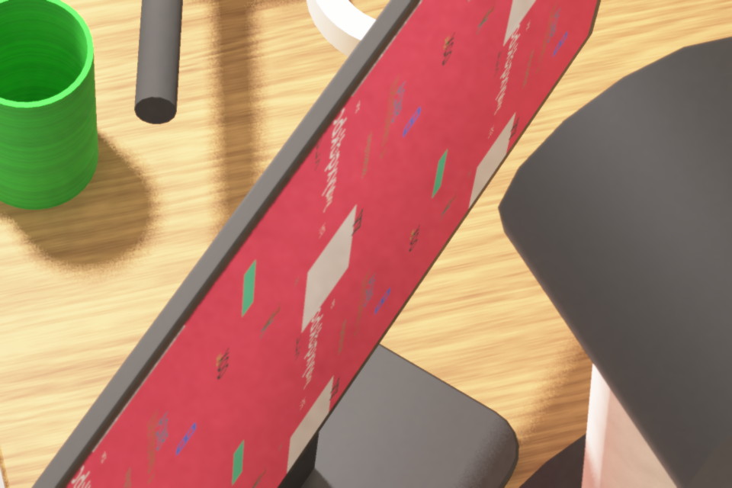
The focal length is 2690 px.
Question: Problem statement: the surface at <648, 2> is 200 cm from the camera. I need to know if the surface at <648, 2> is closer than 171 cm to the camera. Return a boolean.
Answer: False

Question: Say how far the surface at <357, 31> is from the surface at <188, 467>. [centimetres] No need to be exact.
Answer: 62

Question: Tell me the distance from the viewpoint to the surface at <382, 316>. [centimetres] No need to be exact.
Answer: 166

